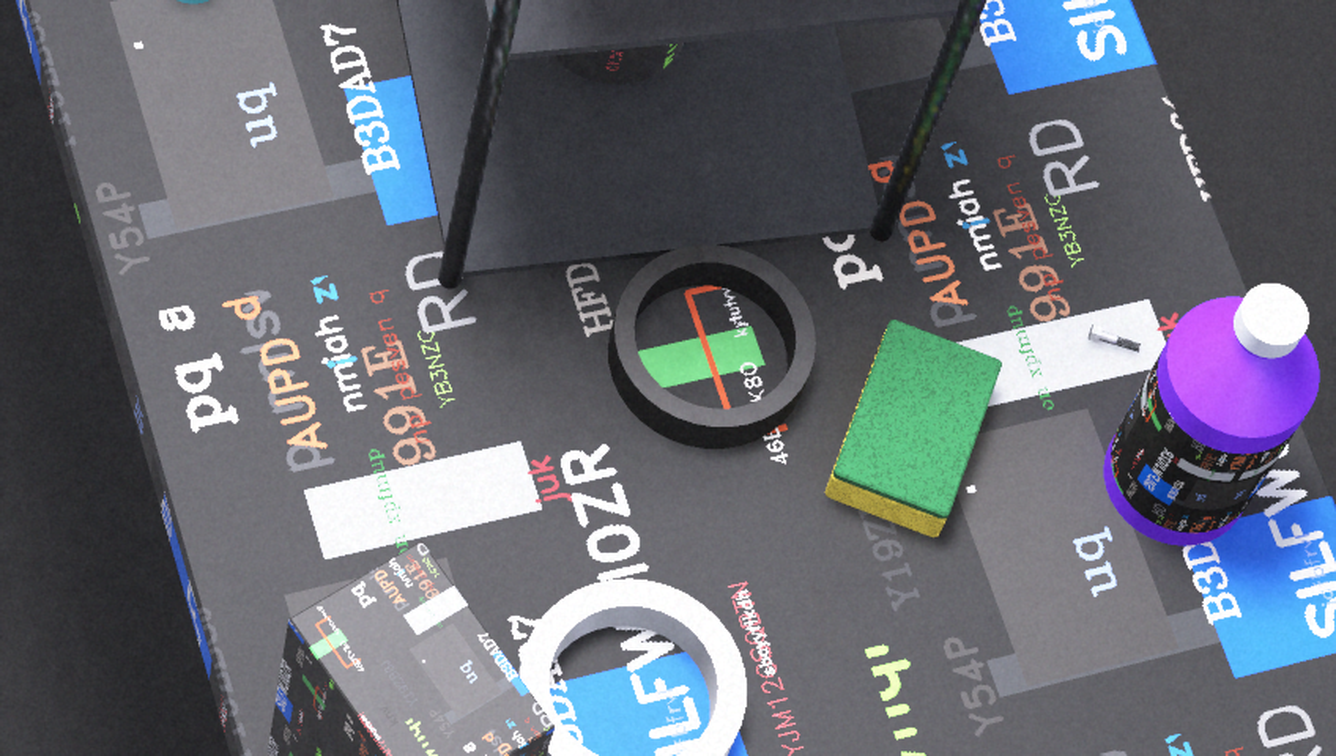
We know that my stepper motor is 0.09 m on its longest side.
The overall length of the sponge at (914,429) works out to 0.09 m.
